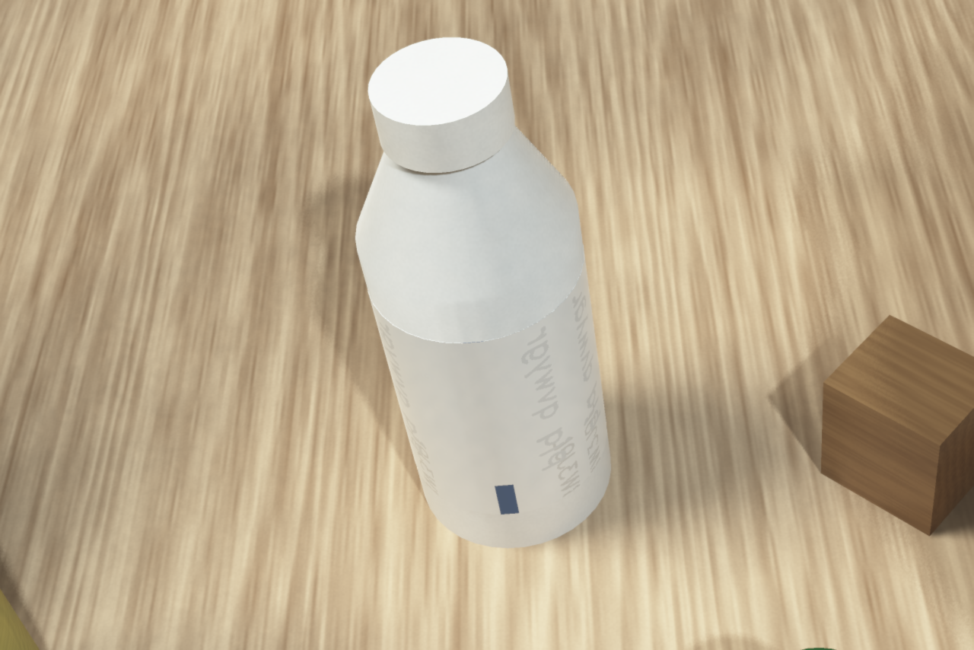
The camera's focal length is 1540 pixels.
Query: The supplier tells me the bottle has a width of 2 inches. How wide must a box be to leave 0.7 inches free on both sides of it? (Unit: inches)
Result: That comes to 3.4 inches.
